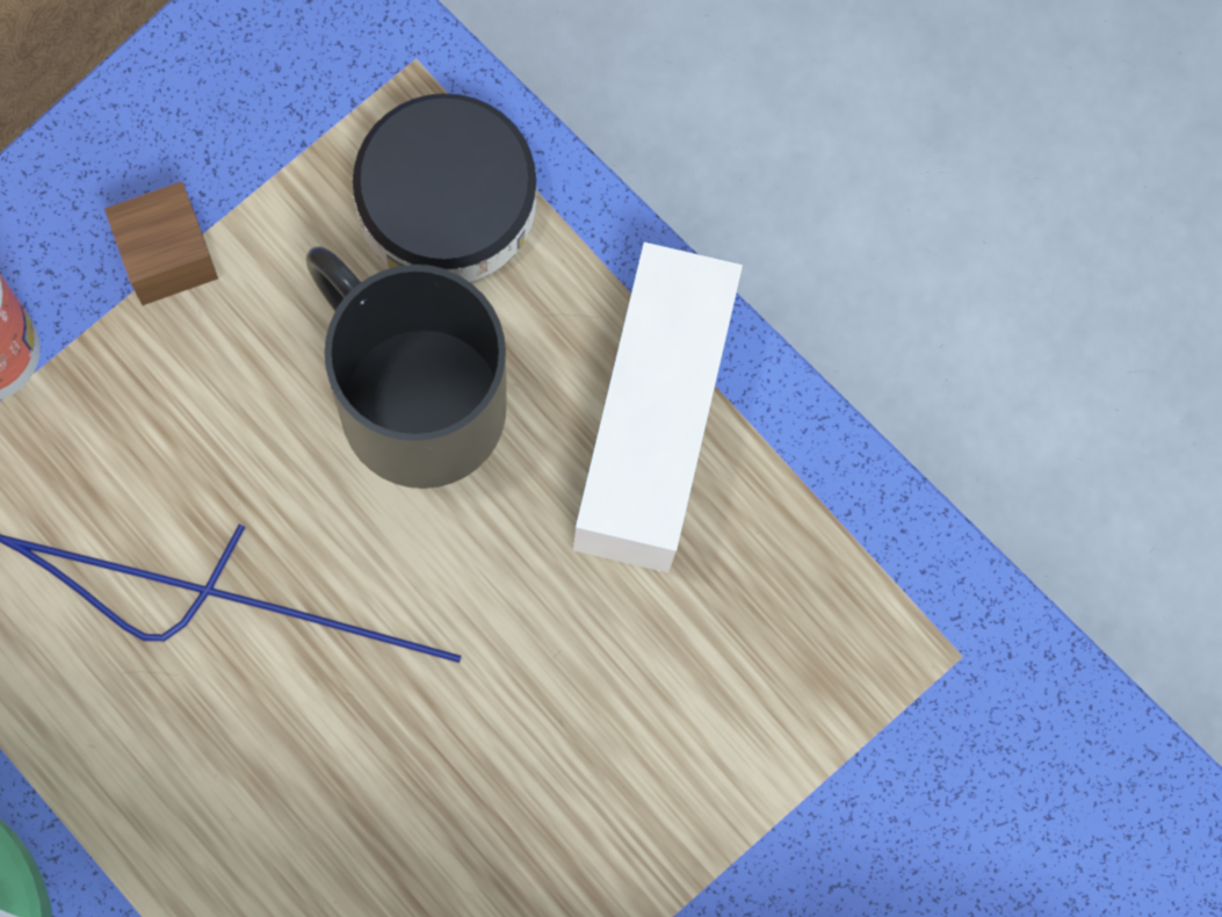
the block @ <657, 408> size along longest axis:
0.142 m
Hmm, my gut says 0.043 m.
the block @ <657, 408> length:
0.142 m
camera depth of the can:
1.174 m
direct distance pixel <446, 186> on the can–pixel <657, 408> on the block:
0.147 m
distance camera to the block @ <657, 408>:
1.131 m
